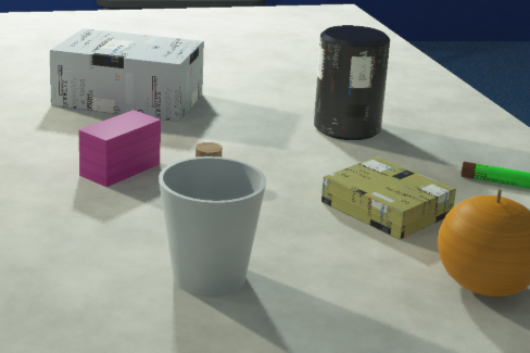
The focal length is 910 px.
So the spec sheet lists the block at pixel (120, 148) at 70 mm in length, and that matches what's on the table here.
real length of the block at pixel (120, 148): 70 mm
